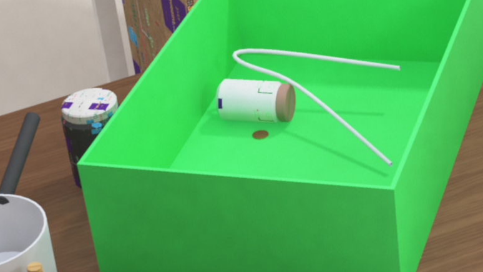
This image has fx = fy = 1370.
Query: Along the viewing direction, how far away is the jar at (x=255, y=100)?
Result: 202cm
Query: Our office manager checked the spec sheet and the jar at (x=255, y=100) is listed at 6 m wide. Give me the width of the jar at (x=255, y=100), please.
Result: I think there's been a mix-up: it looks like 6cm, not 6 m.
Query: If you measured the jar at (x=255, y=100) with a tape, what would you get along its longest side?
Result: 12cm
